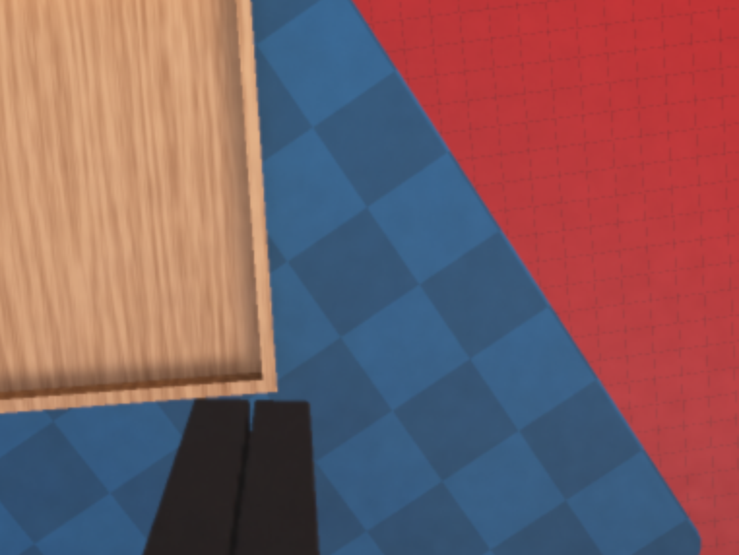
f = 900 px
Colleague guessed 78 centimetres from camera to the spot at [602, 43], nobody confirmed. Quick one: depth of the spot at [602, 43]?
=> 36 centimetres
